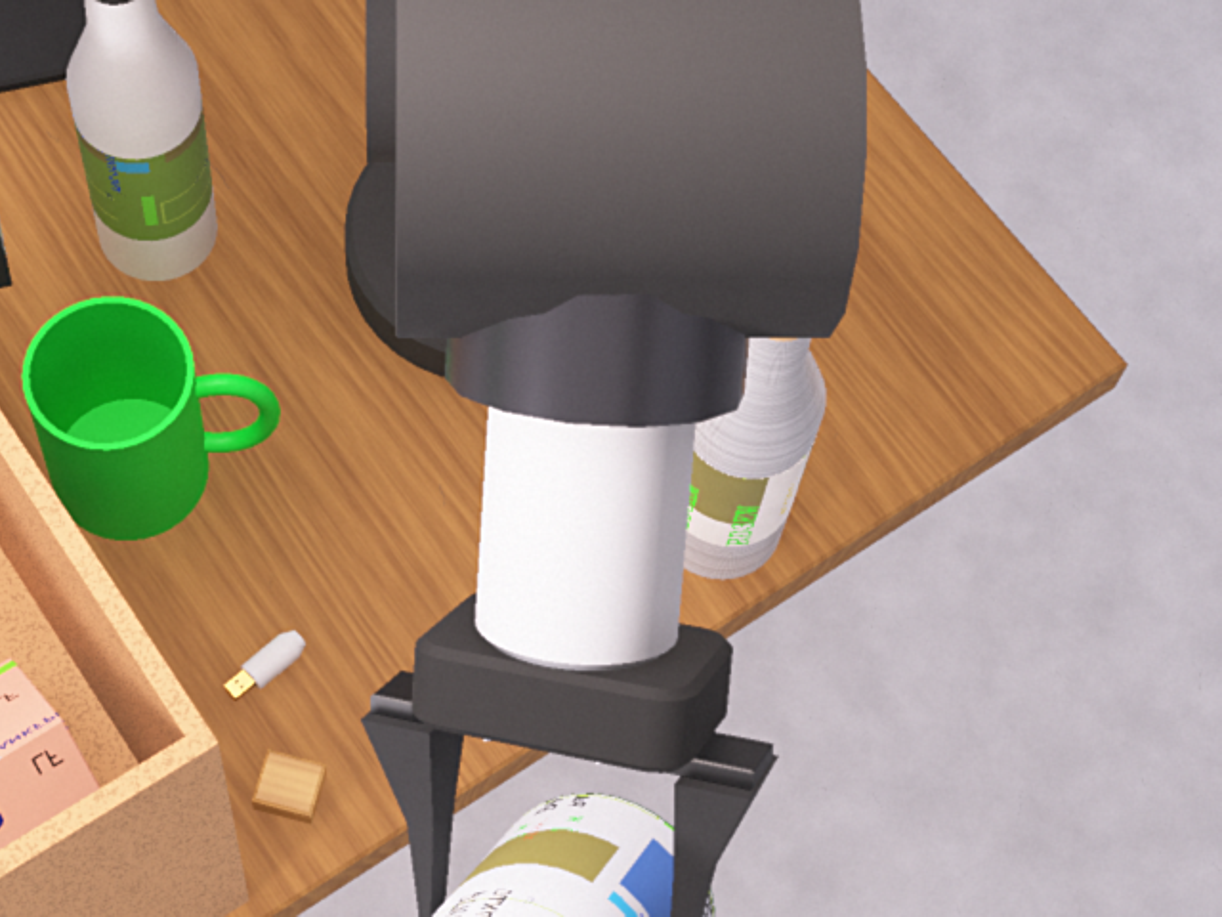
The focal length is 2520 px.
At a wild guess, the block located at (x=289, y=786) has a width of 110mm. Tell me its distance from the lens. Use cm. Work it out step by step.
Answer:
Actual size ≈ 2.8 cm
Endpoints: (260, 778), (319, 794)
Size in the image = √((319 - 260)² + (794 - 778)²) = 61 px
Depth = focal length · actual size / size in the image = 2520 · 2.8 / 61 = 115.7 cm
